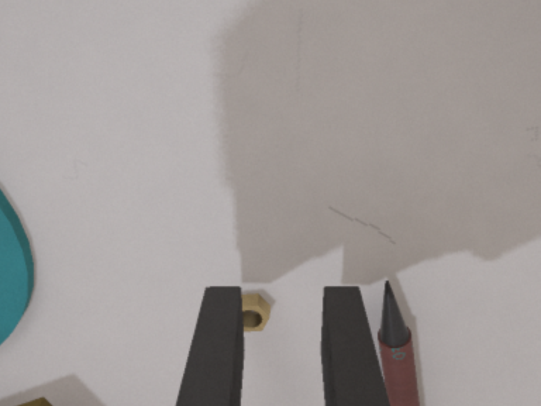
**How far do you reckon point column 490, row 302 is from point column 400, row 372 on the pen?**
1.3 inches.

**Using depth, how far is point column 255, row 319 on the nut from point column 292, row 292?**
0.5 inches.

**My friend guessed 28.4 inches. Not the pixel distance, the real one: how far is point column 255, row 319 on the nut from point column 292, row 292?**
0.5 inches.

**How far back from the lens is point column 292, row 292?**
6 inches.

